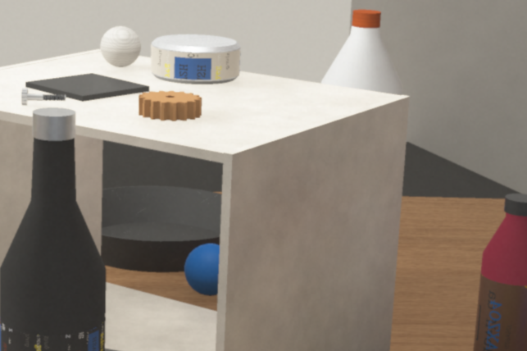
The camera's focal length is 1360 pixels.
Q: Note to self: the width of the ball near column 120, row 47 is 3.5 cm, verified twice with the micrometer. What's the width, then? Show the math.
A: True size = 3.5 cm (your figure)
So the width is 3.5 cm.
